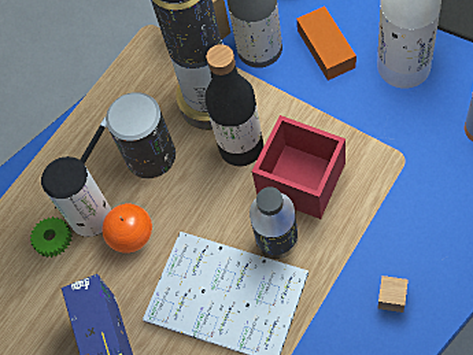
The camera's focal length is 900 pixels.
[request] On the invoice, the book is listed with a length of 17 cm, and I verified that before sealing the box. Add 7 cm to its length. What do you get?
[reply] 24 cm.
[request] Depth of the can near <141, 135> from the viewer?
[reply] Around 107.7 cm.
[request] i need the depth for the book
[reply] Around 109.1 cm.
